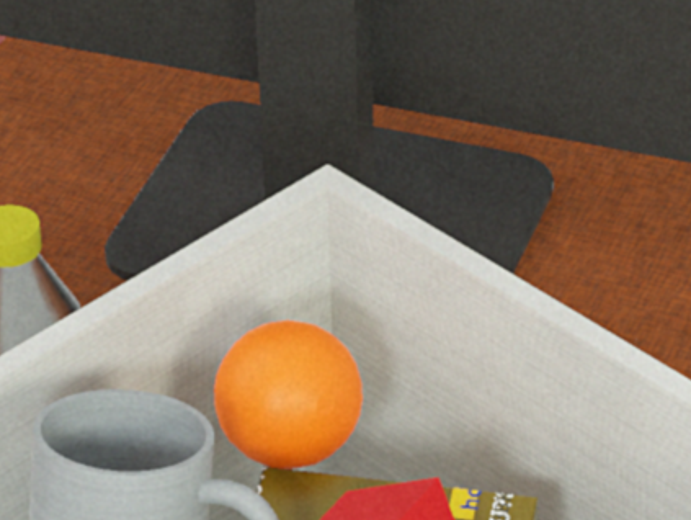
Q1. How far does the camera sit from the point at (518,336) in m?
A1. Approx. 1.25 m

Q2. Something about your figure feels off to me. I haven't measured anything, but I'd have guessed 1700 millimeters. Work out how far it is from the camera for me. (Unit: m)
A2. Approx. 1.25 m

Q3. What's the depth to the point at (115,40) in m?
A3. Approx. 1.62 m

